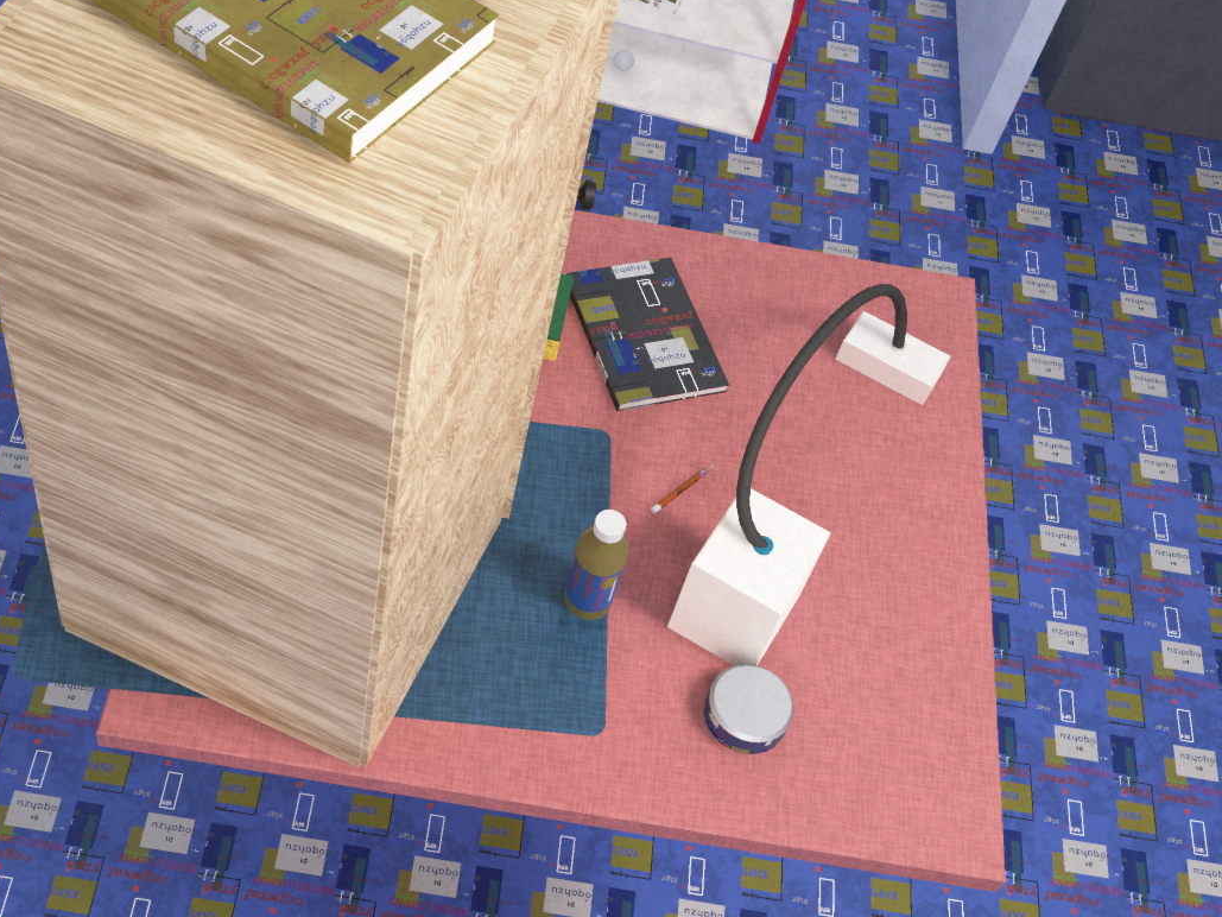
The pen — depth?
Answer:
about 1.827 metres
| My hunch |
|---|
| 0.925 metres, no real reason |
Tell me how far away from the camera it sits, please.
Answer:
about 1.827 metres
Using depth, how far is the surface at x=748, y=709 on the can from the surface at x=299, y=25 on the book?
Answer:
about 0.848 metres
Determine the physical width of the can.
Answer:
about 0.084 metres
